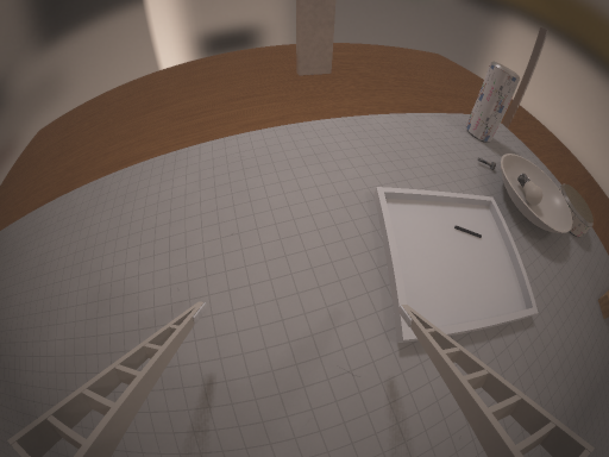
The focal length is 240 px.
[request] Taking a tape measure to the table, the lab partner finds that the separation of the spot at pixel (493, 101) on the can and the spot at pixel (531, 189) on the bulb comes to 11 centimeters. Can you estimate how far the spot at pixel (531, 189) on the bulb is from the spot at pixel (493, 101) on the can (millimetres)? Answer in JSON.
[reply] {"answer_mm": 110}
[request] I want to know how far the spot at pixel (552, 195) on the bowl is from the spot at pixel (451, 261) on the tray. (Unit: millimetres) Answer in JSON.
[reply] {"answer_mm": 191}
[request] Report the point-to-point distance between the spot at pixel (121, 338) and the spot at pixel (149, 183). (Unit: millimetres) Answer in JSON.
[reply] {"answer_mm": 133}
